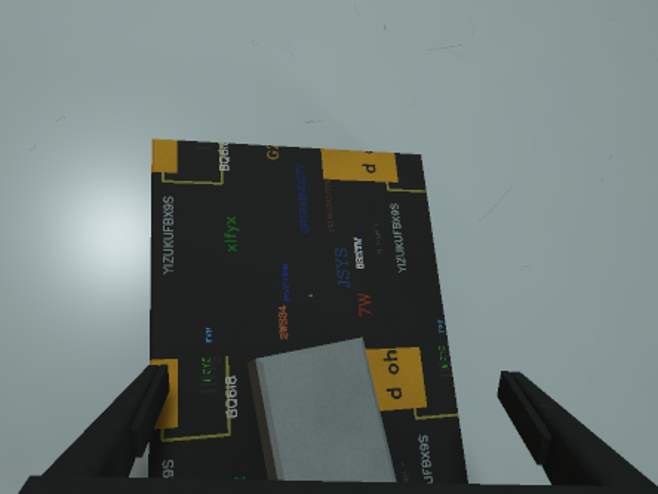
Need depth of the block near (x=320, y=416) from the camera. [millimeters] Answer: 142
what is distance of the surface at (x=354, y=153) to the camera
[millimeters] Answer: 191
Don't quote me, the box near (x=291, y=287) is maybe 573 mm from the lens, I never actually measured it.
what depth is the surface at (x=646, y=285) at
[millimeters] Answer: 242
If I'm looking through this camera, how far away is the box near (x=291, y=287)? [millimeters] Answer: 169
